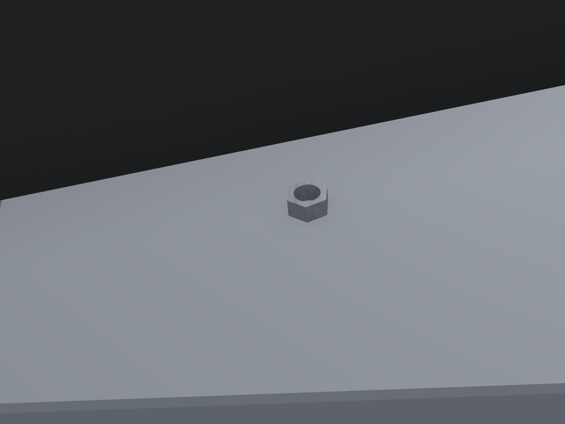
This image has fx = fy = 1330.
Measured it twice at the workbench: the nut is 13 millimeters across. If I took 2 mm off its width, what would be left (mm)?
11
